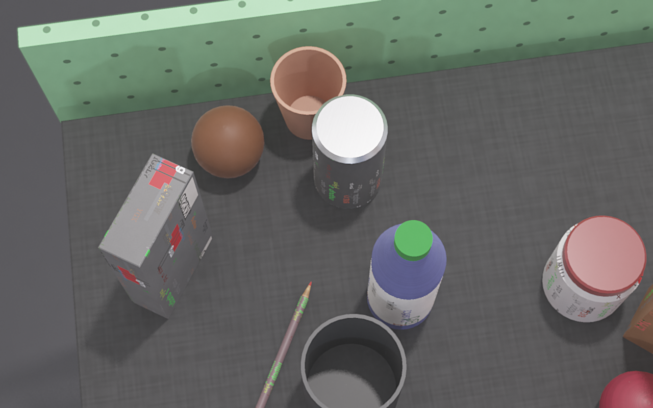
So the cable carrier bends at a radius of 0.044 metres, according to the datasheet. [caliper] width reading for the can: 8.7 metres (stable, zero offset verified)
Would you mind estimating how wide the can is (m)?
About 0.063 metres, going by the photo. Is 8.7 metres a typo?
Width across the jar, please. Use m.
0.075 metres
